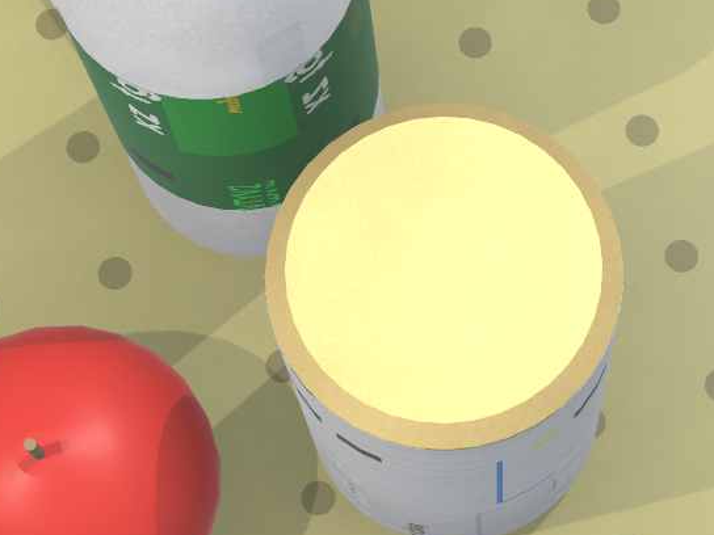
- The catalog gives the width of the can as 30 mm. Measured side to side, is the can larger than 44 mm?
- nope
